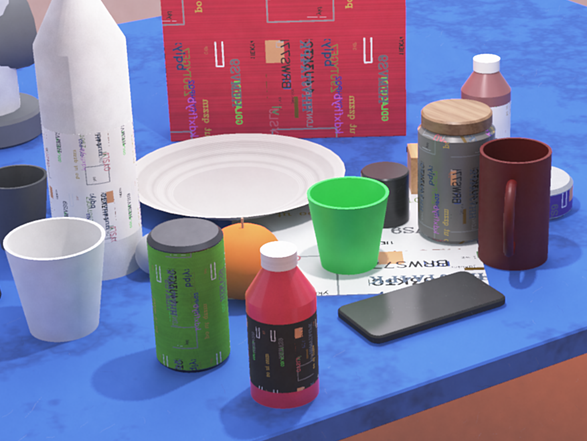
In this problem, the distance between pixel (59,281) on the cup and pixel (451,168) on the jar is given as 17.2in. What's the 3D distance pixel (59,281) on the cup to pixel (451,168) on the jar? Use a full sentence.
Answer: A string stretched from pixel (59,281) on the cup to pixel (451,168) on the jar would measure 17.2in.
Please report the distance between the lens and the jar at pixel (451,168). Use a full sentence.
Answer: Seen from the camera, the jar at pixel (451,168) lies at a depth of 60.6in.
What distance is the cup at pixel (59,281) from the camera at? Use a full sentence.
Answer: Along the camera's viewing axis, the cup at pixel (59,281) is 54.2in out.
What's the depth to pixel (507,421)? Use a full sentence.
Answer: Seen from the camera, pixel (507,421) lies at a depth of 103.8in.
